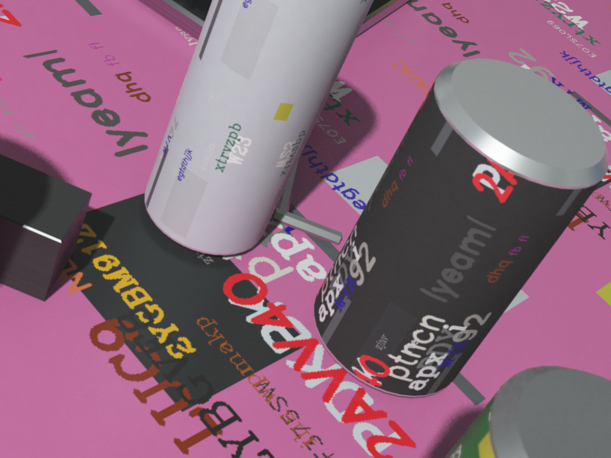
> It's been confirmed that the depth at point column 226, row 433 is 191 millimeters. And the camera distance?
191 millimeters
